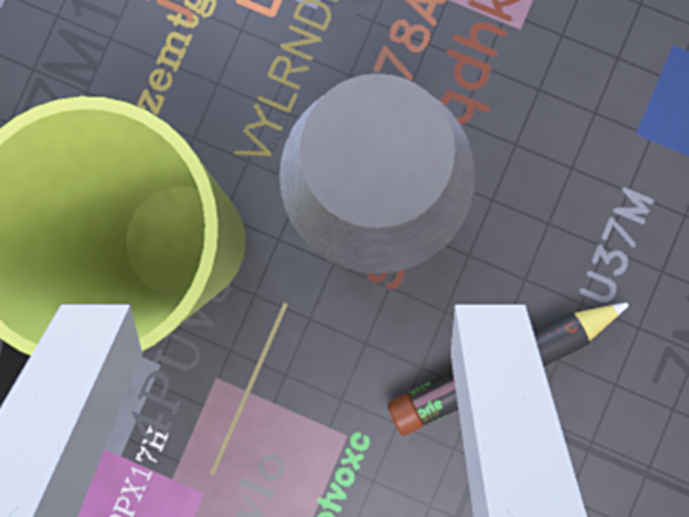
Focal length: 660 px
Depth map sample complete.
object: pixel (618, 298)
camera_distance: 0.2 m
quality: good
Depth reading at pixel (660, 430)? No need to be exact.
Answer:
0.2 m
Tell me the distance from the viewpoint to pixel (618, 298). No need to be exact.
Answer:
0.2 m
